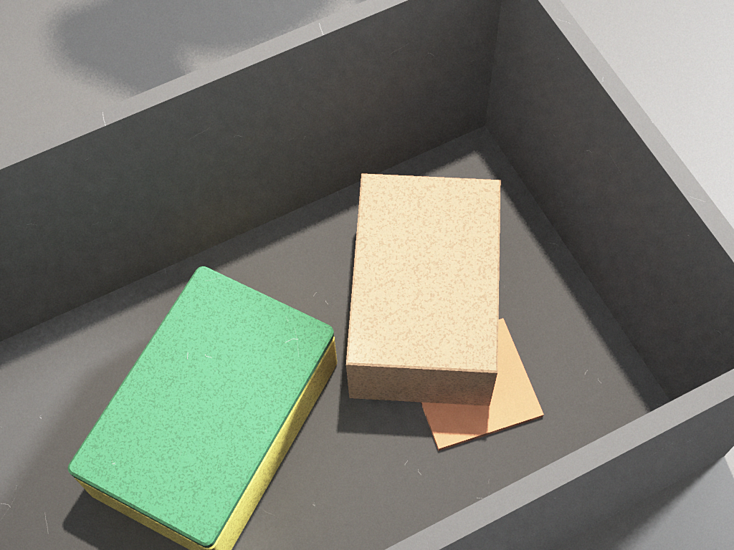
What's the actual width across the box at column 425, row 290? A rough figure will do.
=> 6 cm or so.
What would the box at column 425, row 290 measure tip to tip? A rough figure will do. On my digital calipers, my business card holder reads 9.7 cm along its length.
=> Approximately 10 cm.
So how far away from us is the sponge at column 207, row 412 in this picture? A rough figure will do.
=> 44 cm, roughly.
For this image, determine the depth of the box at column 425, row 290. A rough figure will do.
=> Roughly 45 cm.
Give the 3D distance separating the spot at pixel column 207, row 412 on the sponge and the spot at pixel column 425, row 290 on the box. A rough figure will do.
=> Approximately 10 cm.
